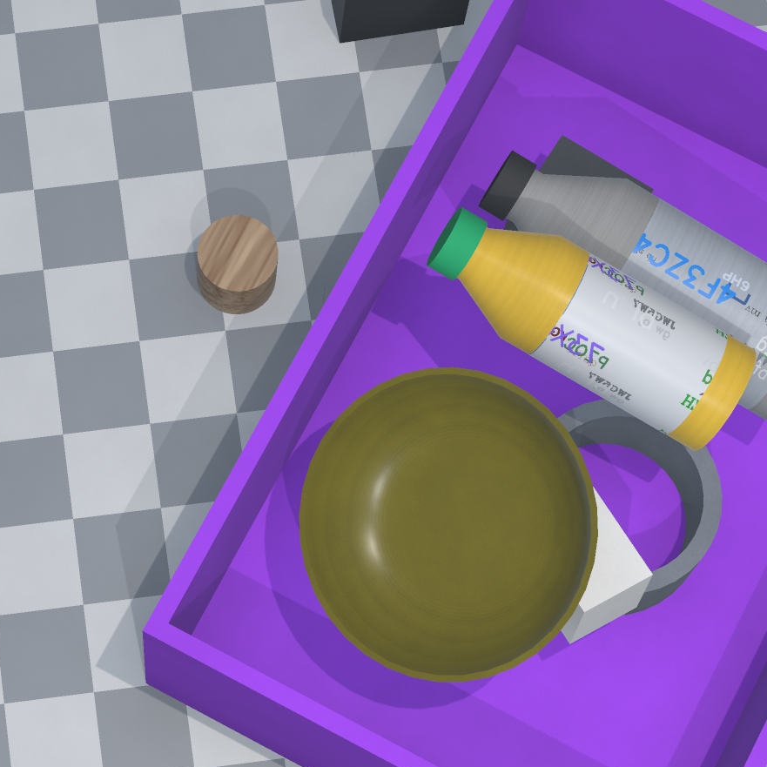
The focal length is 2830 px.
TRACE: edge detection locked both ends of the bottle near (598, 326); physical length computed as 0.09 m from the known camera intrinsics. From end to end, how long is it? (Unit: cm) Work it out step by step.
True size ≈ 9.0 cm (from the question)
No estimate is needed, so the answer is 9.0 cm.
